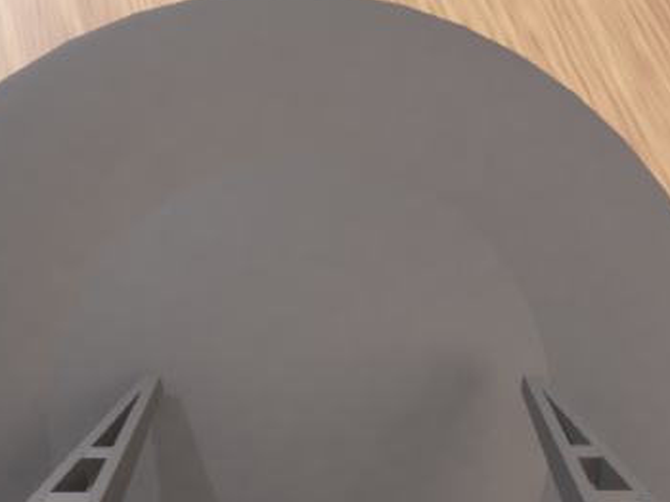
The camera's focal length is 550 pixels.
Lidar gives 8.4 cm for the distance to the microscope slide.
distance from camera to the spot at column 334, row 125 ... 16.3 cm.
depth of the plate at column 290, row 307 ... 15.2 cm.
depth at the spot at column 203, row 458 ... 14 cm.
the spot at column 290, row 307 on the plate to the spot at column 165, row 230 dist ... 4.1 cm.
